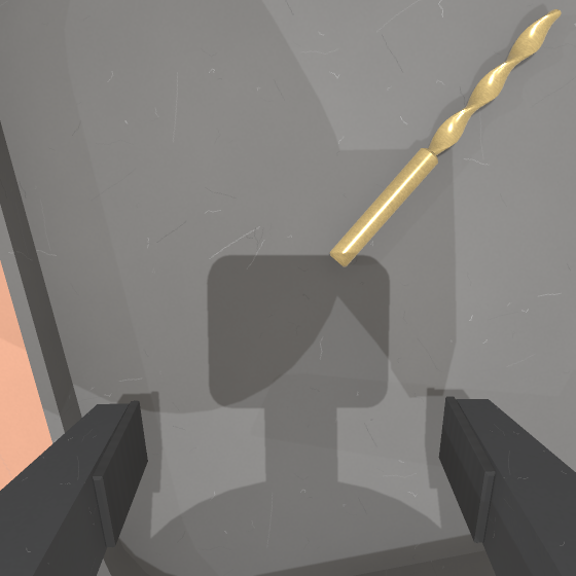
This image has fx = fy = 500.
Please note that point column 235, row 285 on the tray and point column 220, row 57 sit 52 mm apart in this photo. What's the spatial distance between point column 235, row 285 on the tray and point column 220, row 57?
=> 52 mm
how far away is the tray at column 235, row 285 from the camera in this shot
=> 119 mm
